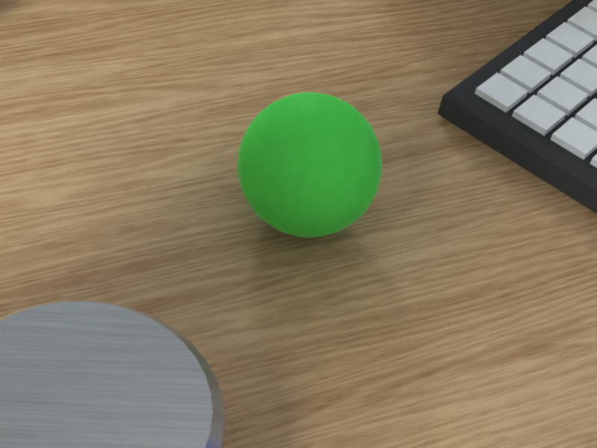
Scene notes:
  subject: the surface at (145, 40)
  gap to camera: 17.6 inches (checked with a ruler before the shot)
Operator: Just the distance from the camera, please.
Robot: 17.6 inches.
